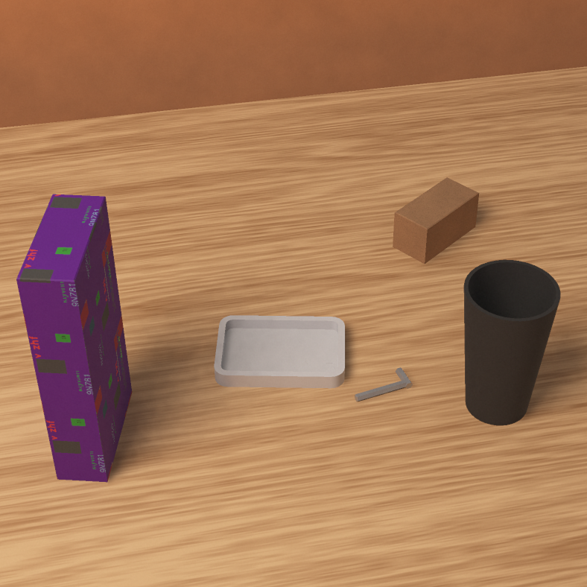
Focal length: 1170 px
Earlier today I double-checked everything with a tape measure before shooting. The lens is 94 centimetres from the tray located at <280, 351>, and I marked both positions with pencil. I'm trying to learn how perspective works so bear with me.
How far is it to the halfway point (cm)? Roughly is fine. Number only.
47

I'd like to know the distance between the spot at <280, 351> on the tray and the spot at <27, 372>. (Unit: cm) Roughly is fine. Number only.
20

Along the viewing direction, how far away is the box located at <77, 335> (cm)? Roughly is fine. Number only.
75

